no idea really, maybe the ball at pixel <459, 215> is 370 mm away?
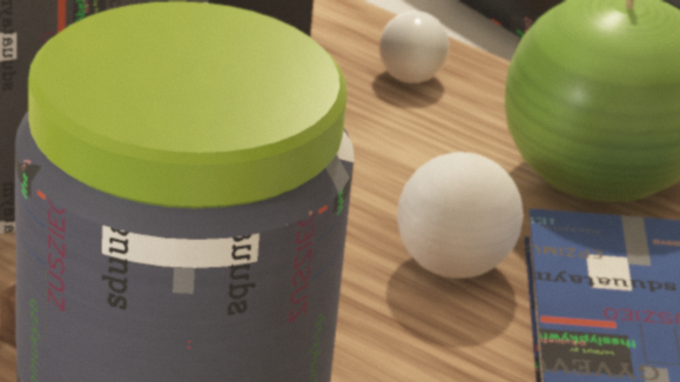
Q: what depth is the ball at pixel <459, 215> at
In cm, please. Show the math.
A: Real size ≈ 3.9 cm
Endpoints: (397, 215), (522, 215)
Size in pixels = 522 − 397 = 125 px
Focal length ≈ 2220 px
Depth = focal length × real size / size in pixels = 2220 × 3.9 / 125 = 69.3 cm
